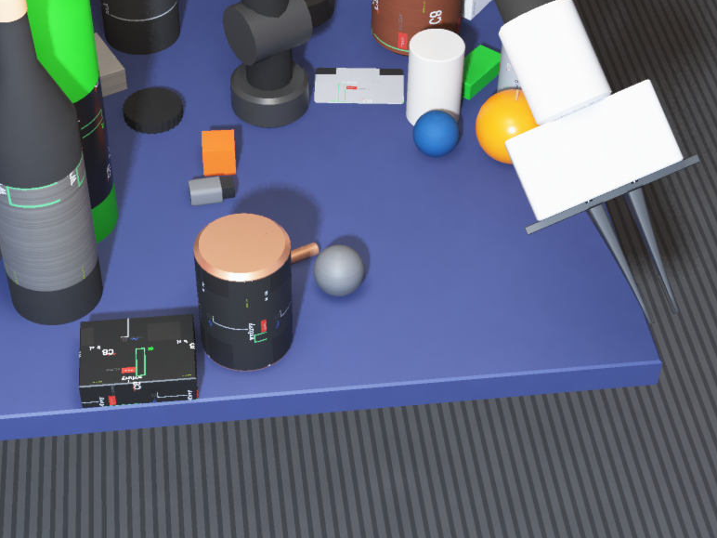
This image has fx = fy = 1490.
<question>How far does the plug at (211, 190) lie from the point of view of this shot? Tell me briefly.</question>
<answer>It's roughly 131.6 centimeters from the lens.</answer>
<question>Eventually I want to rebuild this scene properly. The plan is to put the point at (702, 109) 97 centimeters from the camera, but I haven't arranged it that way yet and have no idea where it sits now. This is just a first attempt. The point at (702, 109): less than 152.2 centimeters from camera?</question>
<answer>No</answer>
